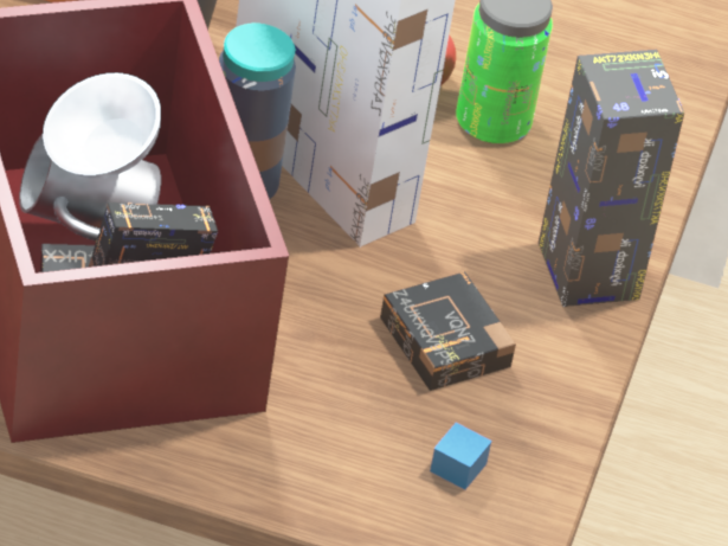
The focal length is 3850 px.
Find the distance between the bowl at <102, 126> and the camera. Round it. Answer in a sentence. Measured from the camera, the bowl at <102, 126> is 3m away.
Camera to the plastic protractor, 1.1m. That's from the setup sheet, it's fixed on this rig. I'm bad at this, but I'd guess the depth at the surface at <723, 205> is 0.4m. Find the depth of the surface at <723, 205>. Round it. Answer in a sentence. Relative to the camera, the surface at <723, 205> sits at a depth of 4m.
